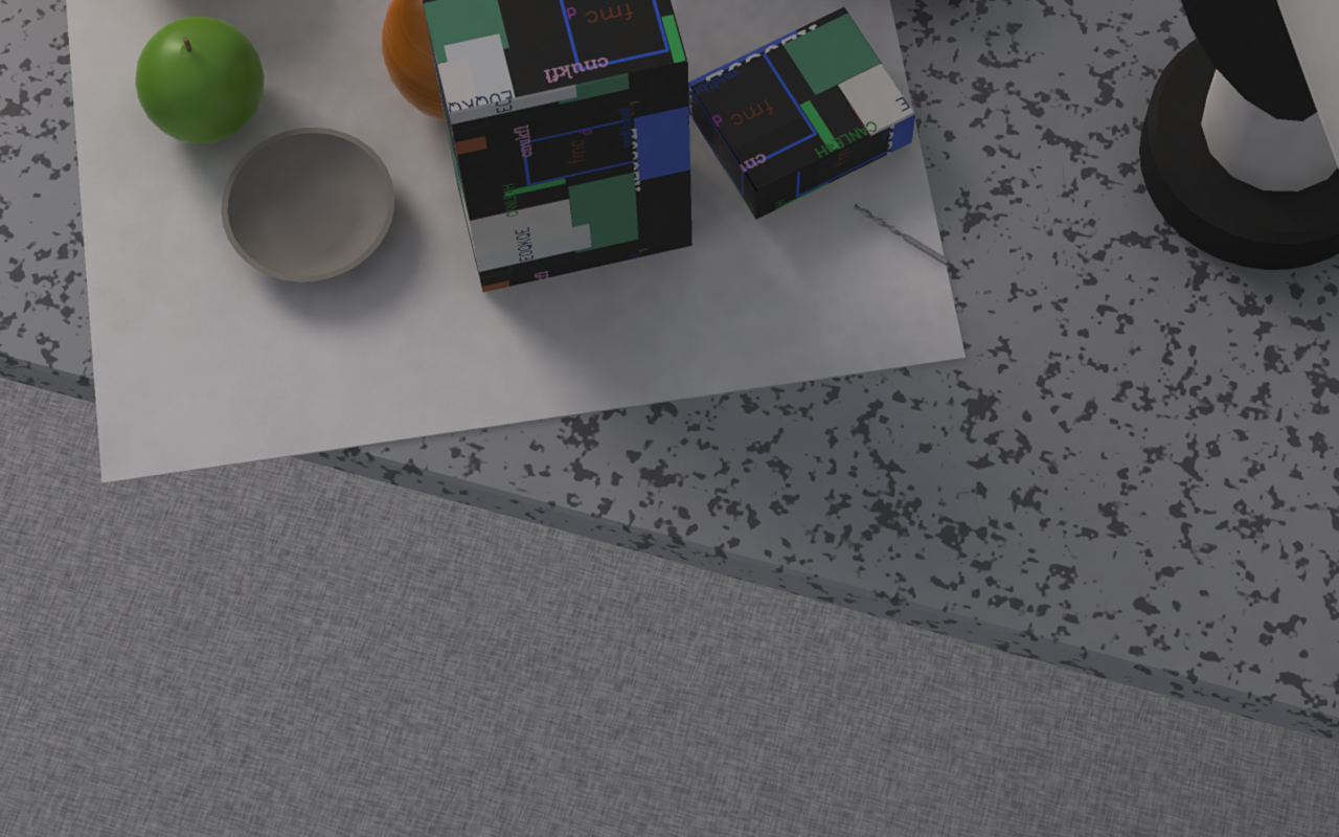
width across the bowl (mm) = 81
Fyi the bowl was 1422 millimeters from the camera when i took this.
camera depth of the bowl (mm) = 1422
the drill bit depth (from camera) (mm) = 1410
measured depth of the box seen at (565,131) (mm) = 1273
